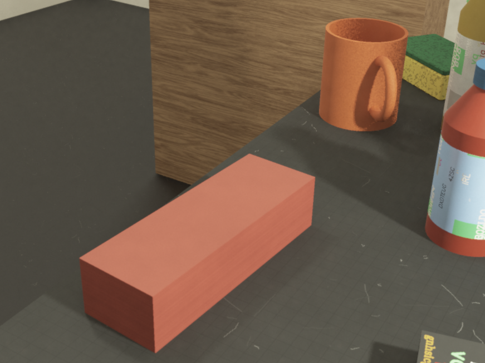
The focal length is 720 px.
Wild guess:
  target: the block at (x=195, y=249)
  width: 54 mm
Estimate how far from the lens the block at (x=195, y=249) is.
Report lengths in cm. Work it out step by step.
Real span ~ 7.1 cm
Opposite edges: (167, 204), (234, 287)
Apparent span = sqrt((234 - 167)**2 + (287 - 204)**2) = 107 px
Distance from the camera = focal length * real span / apparent span = 720 * 7.1 / 107 = 47.8 cm
